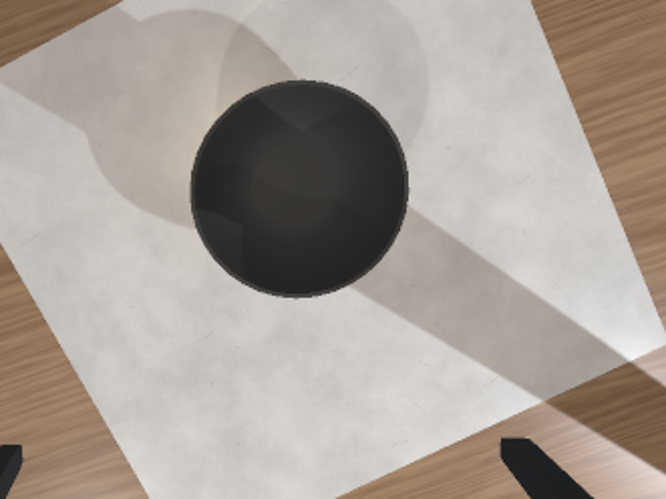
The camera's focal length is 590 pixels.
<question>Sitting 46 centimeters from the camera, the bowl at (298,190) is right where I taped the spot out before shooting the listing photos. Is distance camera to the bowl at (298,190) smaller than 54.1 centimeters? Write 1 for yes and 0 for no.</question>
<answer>1</answer>
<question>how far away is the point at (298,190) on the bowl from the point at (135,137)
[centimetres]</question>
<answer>13.1 centimeters</answer>
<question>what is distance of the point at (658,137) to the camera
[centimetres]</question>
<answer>51.6 centimeters</answer>
